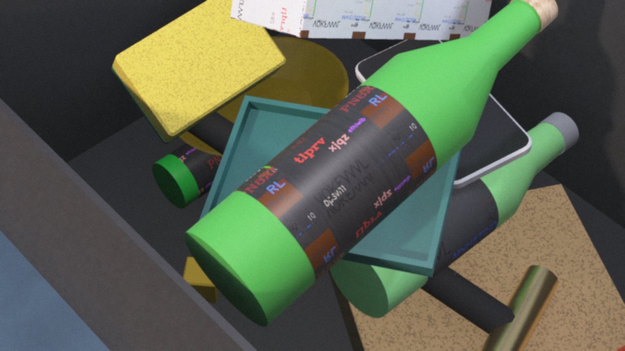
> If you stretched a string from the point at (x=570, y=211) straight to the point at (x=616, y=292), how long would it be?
About 0.082 metres, straight-line.
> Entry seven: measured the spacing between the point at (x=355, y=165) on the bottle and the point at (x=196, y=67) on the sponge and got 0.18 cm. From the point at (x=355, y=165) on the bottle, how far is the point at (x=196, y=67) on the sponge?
I think there's been a mix-up: it looks like 0.183 metres, not 0.18 cm.
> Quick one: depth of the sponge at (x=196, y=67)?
Depth: 0.748 metres.
